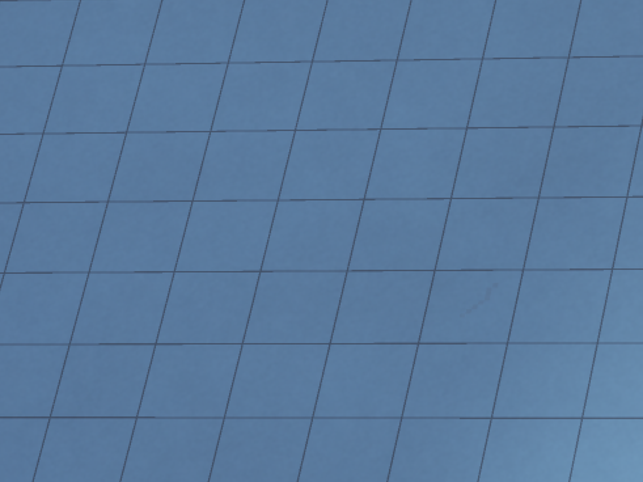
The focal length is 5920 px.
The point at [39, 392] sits 63 cm from the camera.
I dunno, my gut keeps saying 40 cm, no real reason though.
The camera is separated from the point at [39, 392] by 63 cm.
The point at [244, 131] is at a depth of 65 cm.
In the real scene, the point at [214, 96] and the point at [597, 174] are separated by 5 cm, point to point.
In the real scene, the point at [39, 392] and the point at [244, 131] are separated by 4 cm, point to point.
